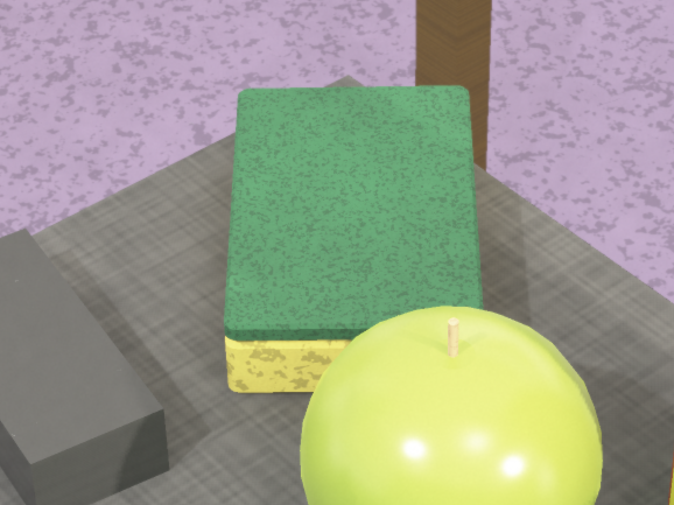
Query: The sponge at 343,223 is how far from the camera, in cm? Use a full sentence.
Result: The sponge at 343,223 has a depth from the camera of 62.5 centimeters.
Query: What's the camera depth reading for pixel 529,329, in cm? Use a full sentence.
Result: The depth of pixel 529,329 is 54.5 centimeters.
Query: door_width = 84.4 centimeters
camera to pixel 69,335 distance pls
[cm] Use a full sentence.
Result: Seen from the camera, pixel 69,335 lies at a depth of 59.7 centimeters.
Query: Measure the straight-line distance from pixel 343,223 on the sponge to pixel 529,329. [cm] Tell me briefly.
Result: Straight-line distance, pixel 343,223 on the sponge to pixel 529,329: 9.5 centimeters.
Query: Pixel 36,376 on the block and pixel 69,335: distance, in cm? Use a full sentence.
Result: The direct distance between pixel 36,376 on the block and pixel 69,335 works out to 1.7 centimeters.
